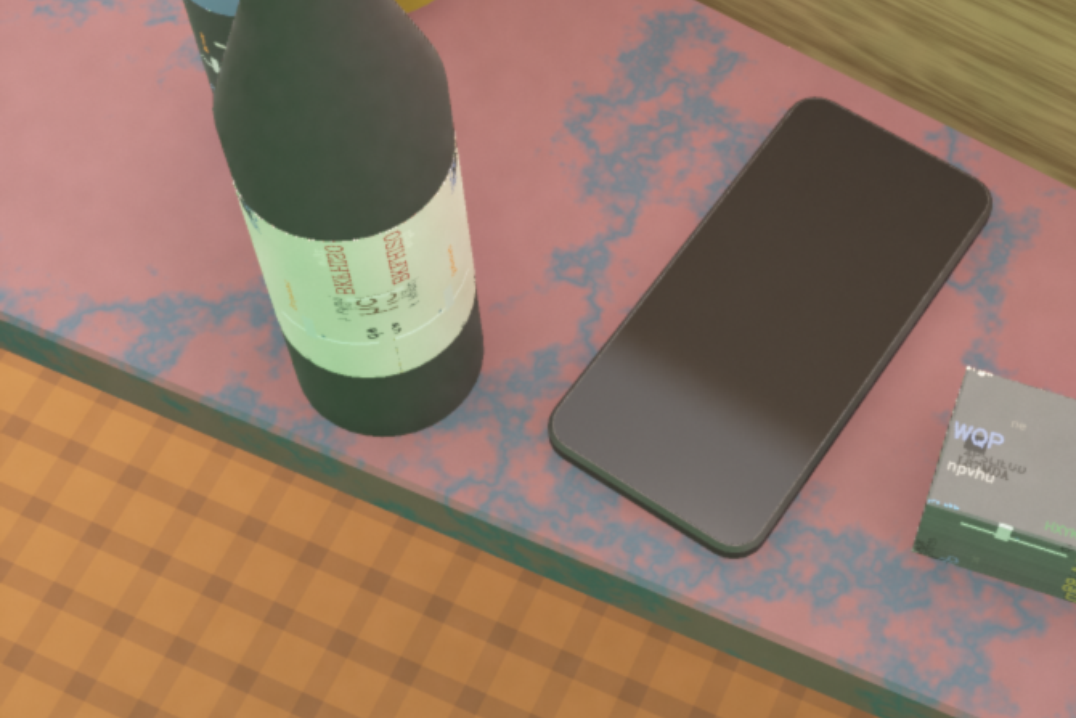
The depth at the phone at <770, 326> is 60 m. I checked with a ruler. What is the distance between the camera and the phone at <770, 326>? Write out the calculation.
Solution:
60 m can't be right, so I'll go by the picture.
Actual size ≈ 7.7 cm
Endpoints: (677, 253), (870, 388)
Apparent size = √((870 - 677)² + (388 - 253)²) = 236 px
Focal length ≈ 1910 px
Distance = focal length × actual size / apparent size = 1910 × 7.7 / 236 = 62.3 cm
